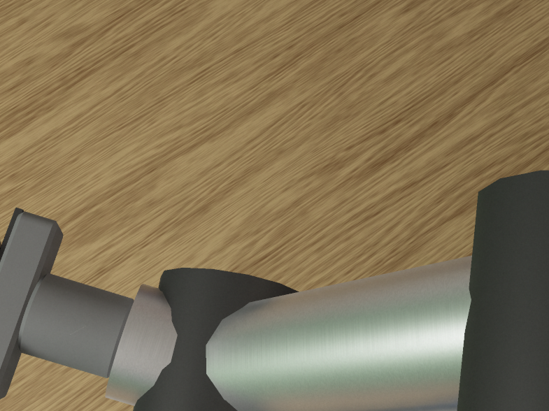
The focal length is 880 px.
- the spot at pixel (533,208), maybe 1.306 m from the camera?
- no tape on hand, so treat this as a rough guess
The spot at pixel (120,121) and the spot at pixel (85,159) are 0.111 m apart.
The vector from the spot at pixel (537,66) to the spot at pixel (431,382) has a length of 1.601 m.
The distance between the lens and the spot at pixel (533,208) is 0.416 m.
